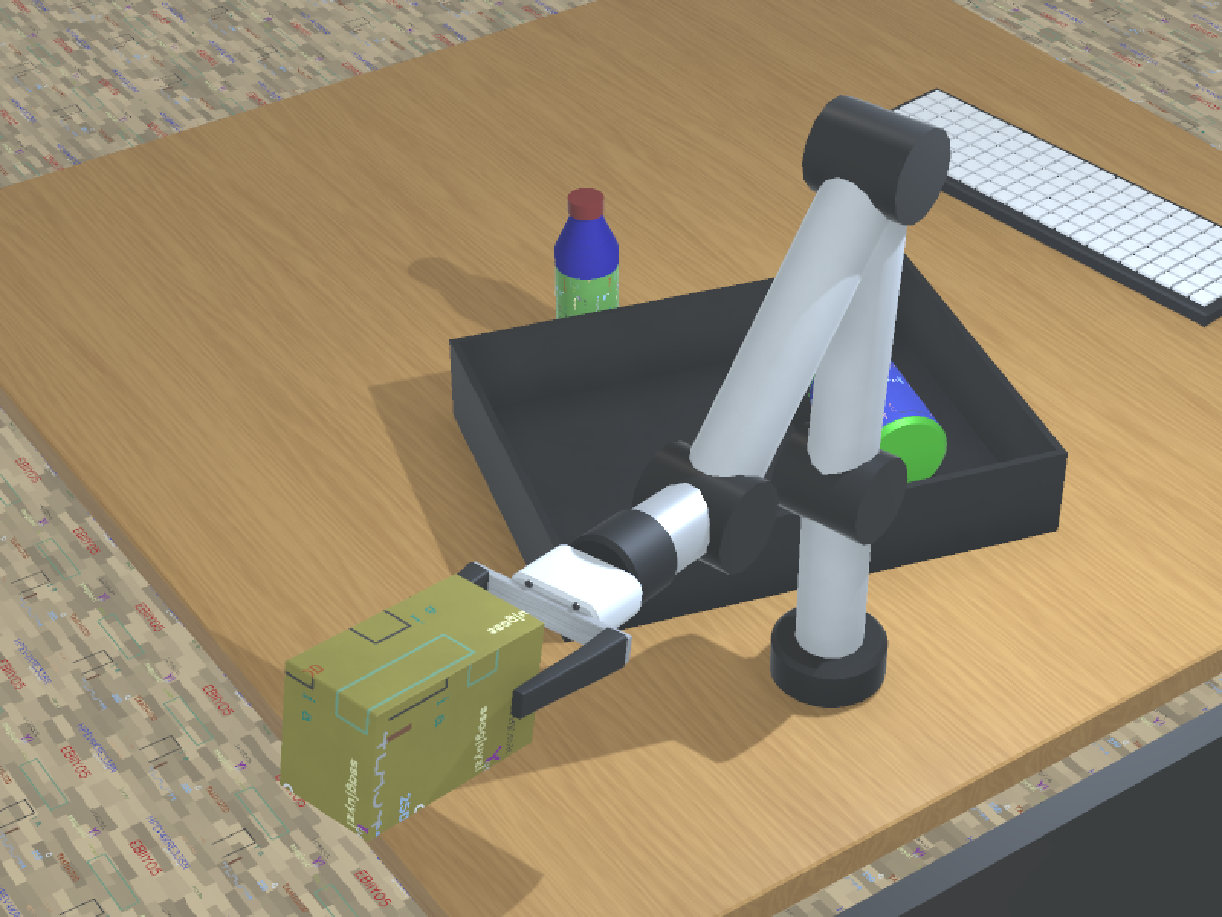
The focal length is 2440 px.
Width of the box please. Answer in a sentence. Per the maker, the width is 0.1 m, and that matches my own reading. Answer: The answer is 0.1 m.
